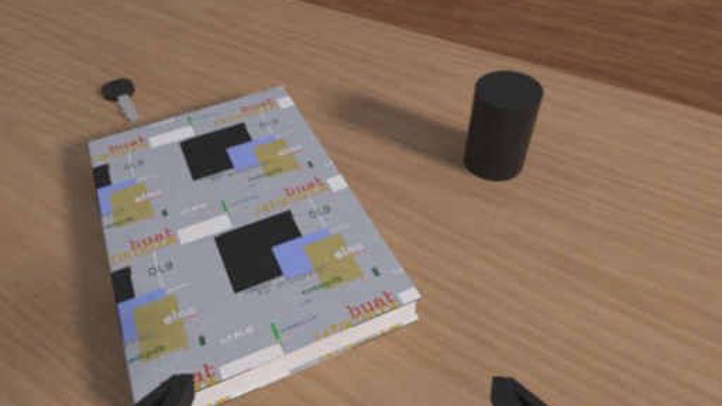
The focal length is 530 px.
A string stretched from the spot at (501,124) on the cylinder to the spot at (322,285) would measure 5 inches.
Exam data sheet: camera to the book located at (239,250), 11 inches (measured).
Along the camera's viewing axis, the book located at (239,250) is 11 inches out.
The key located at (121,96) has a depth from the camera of 16 inches.
